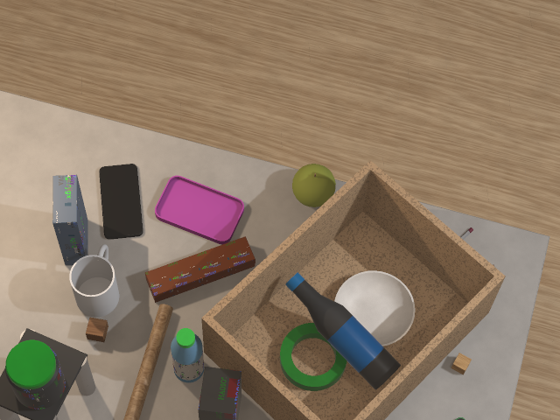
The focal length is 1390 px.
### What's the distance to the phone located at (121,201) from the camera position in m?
2.49 metres or so.

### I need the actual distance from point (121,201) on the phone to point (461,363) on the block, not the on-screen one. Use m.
approx 0.67 metres

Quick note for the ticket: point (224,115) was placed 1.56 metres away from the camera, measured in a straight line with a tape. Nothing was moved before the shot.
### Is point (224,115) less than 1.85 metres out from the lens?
yep

